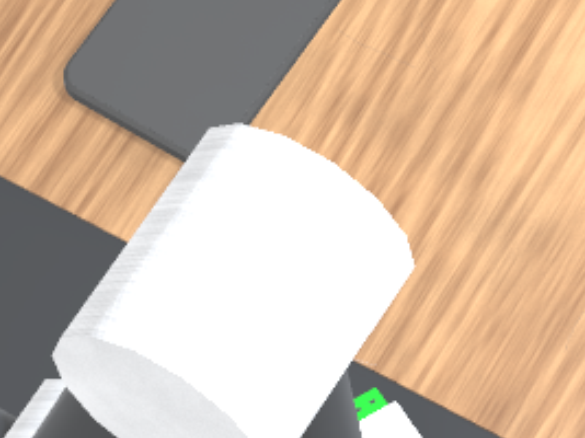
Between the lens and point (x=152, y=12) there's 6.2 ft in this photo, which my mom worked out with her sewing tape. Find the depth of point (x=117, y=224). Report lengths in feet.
Depth: 6.1 ft.
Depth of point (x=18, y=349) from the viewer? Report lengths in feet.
6 ft from the camera.
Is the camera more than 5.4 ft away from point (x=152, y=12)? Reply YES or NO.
YES
